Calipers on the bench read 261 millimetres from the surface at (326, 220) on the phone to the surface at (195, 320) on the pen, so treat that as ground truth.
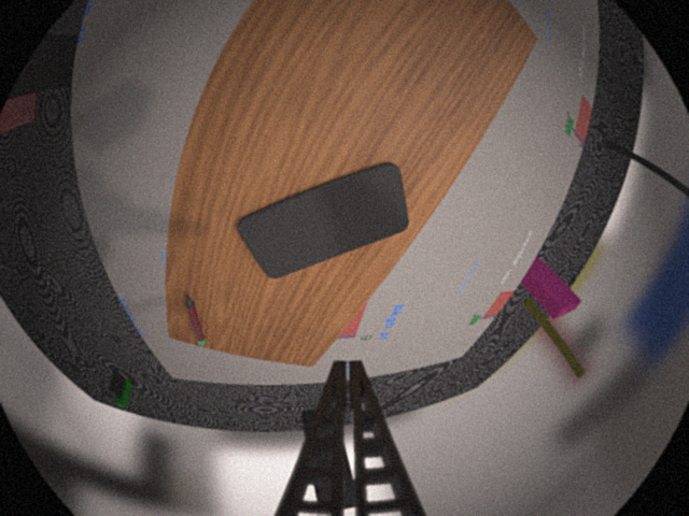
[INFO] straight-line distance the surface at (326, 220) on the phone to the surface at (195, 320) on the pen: 261 millimetres
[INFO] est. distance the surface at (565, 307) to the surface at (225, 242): 1980 millimetres
